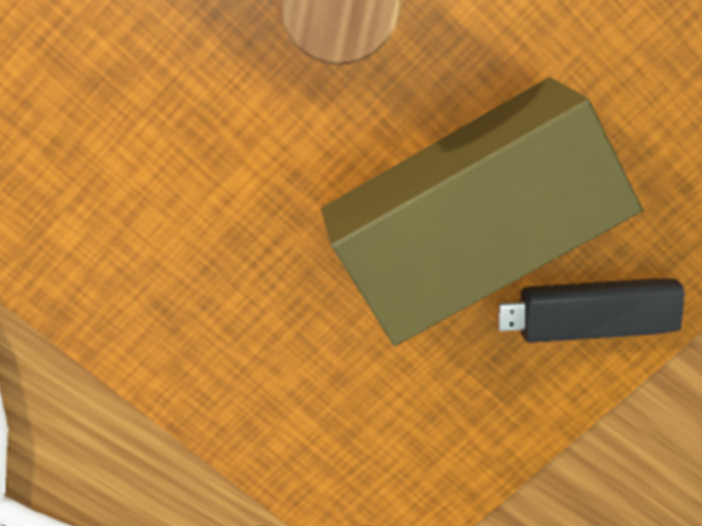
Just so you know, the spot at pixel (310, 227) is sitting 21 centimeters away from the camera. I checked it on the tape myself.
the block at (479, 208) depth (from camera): 19 centimeters
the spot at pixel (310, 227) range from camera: 21 centimeters
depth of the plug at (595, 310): 22 centimeters
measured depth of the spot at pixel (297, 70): 20 centimeters
